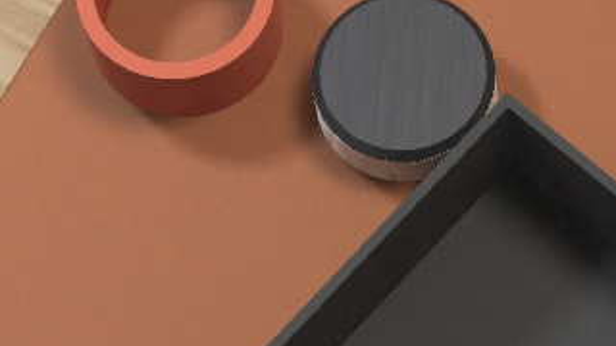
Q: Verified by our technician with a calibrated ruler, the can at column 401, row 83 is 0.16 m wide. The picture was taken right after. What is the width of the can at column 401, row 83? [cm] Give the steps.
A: Actual span ≈ 16.0 cm (from the question)
No estimate is needed, so the answer is 16.0 cm.
